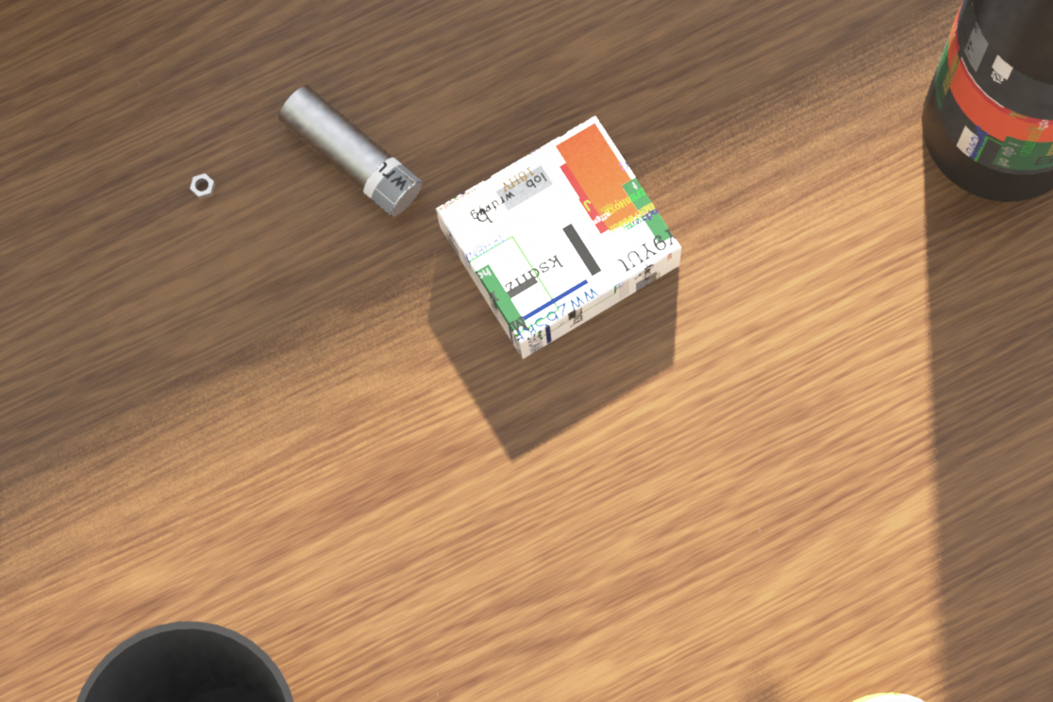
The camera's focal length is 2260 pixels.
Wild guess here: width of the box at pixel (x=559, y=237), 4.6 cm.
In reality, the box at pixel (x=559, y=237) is 8.4 cm wide.
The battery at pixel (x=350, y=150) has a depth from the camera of 101.3 cm.
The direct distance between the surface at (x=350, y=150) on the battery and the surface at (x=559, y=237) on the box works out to 10.4 cm.
